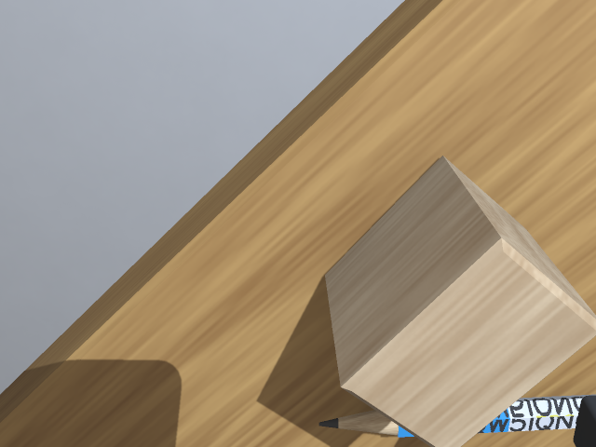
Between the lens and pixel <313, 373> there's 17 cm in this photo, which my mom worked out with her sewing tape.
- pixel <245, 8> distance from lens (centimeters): 82
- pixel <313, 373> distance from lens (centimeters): 17
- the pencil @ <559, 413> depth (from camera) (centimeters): 17
